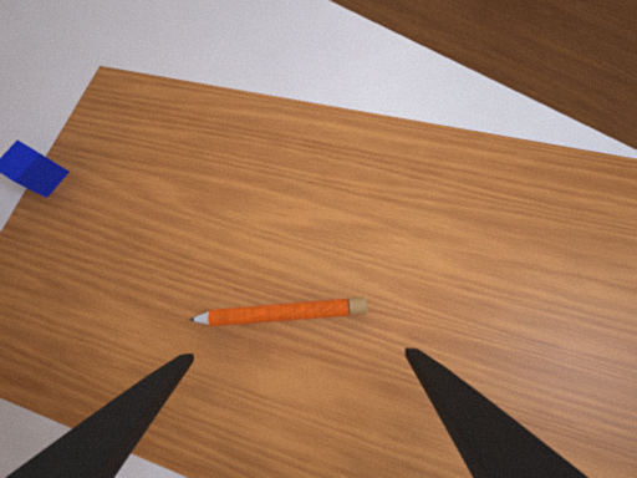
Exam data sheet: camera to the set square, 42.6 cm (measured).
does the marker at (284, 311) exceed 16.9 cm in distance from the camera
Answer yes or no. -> yes
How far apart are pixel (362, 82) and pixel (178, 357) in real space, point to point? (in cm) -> 29.8
